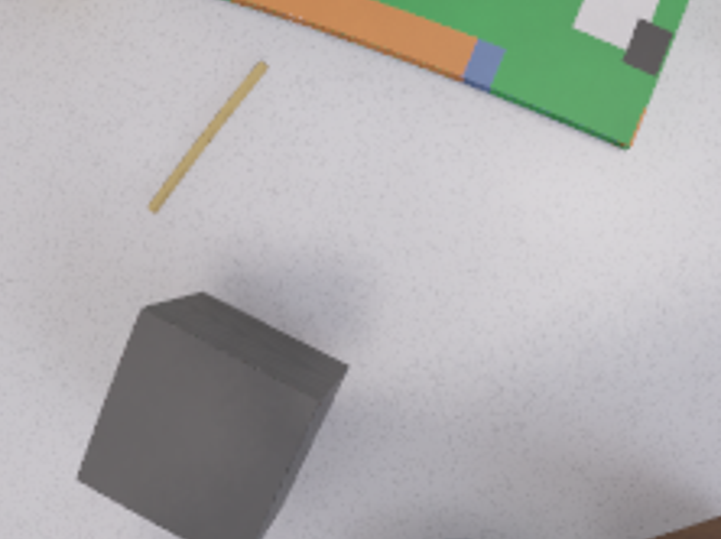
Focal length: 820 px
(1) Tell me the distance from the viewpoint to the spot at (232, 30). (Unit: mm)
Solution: 248 mm
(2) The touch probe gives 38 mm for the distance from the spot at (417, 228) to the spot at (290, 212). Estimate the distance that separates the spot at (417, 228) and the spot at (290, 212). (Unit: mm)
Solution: 38 mm
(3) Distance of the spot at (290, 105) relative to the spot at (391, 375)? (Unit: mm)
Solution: 86 mm
